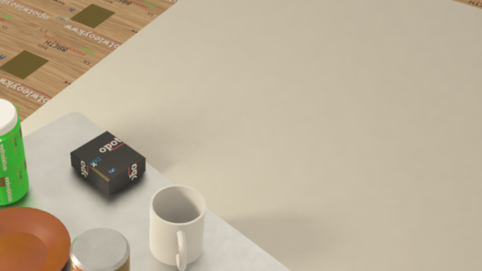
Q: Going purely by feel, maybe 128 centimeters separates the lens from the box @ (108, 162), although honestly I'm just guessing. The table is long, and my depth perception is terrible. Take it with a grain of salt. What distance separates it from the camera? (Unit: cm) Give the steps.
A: Real span ~ 9.6 cm
Edge pixels: (85, 143), (132, 180)
Span in pixels = sqrt((132 - 85)**2 + (180 - 143)**2) = 60 px
Focal length ~ 760 px
Distance = focal length * real span / span in pixels = 760 * 9.6 / 60 = 121.6 cm
